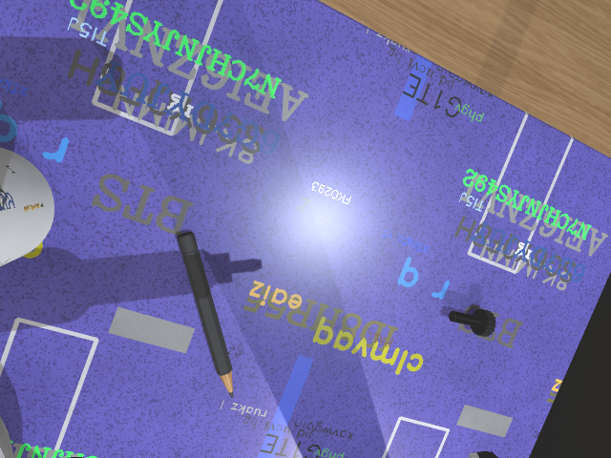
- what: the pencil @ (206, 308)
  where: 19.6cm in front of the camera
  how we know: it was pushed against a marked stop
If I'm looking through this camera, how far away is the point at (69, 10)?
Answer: Roughly 17.2cm
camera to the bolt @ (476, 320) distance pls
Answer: Roughly 22.8cm
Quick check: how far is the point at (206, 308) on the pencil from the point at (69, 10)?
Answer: Roughly 14.5cm
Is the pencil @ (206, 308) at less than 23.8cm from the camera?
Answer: Yes
